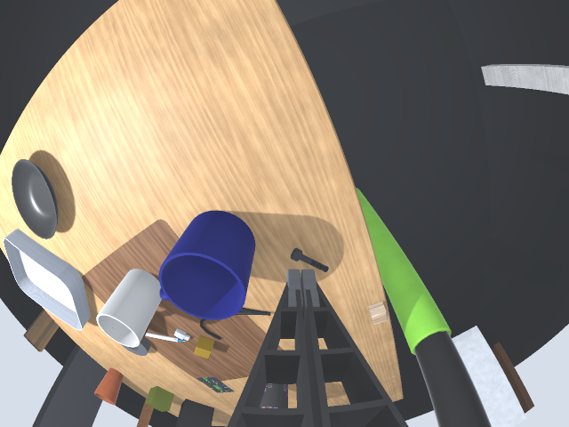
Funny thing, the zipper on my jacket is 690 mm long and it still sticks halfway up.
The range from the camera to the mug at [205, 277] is 291 mm.
